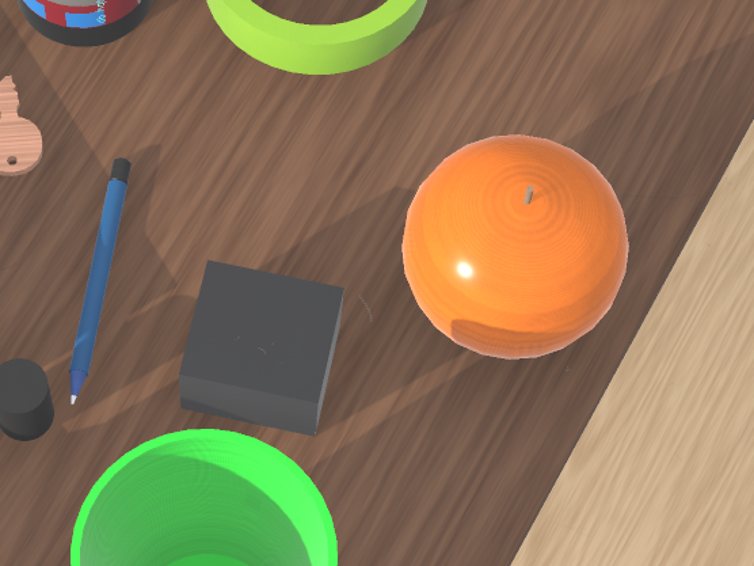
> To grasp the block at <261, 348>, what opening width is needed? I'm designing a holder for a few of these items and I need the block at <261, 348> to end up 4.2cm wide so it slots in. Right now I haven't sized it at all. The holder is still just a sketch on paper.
5.3cm
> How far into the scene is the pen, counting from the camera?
85.2cm
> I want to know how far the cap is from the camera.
80.9cm
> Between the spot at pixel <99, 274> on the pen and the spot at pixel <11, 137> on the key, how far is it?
7.1cm
